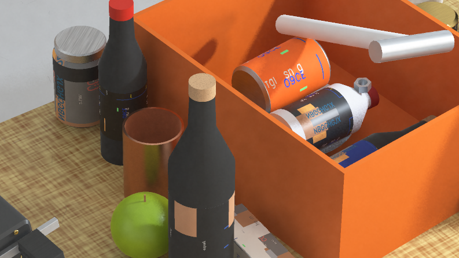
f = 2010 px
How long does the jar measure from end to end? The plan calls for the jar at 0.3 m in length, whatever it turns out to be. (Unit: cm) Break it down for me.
Distance from the camera ~ 258.8 cm
Edges: (72, 126), (81, 25)
Span in pixels = sqrt((81 - 72)**2 + (126 - 25)**2) = 101 px
Physical span = distance from the camera * span in pixels / focal length = 258.8 * 101 / 2010 = 13.0 cm
